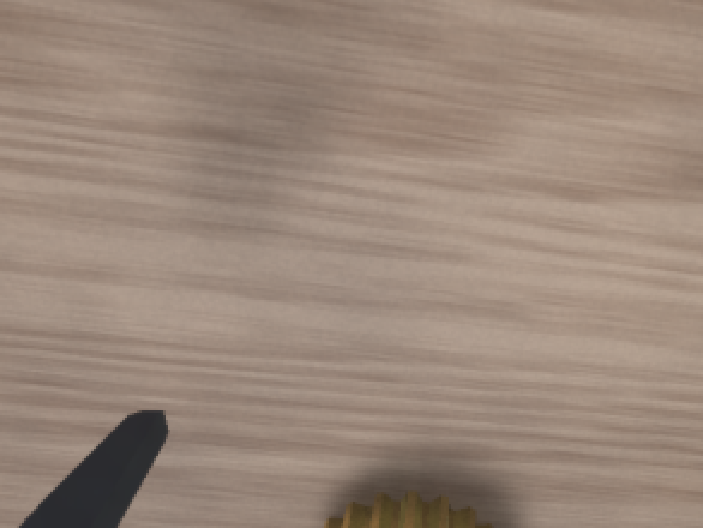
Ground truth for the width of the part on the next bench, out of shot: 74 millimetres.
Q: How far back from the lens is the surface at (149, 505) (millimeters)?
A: Roughly 141 millimetres.
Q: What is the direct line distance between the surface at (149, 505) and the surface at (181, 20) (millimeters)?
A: Roughly 88 millimetres.
